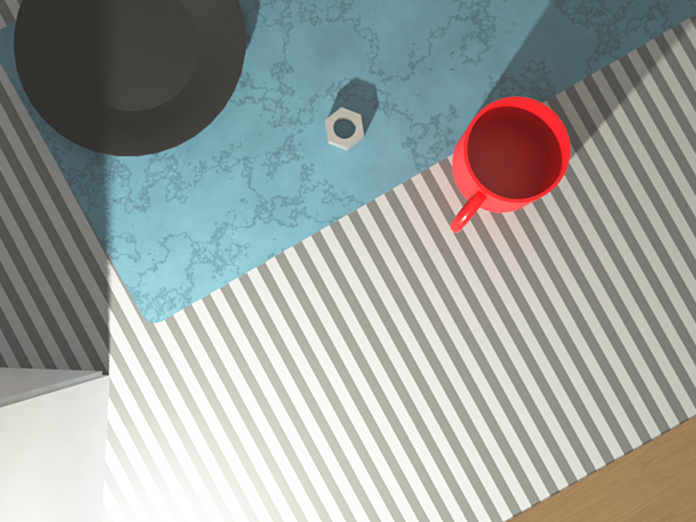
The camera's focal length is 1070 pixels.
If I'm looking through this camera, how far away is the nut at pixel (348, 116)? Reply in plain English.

It's 95.4 centimeters away.

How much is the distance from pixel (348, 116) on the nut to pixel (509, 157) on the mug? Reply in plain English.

Roughly 15 centimeters in a straight line.

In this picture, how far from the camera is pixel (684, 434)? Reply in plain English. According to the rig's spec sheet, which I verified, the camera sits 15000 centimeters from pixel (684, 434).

It looks closer to 189.9 centimeters, so I'd double-check that 15000 centimeters.

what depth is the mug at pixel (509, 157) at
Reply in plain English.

It's roughly 96.6 centimeters from the lens.

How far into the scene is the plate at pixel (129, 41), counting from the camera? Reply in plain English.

Depth: 96.9 centimeters.

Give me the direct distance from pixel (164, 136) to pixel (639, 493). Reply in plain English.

It's about 127 centimeters.

